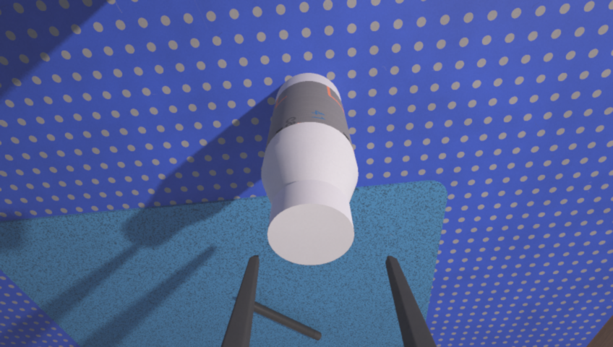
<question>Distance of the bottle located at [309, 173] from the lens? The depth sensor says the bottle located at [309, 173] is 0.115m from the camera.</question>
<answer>0.115m</answer>
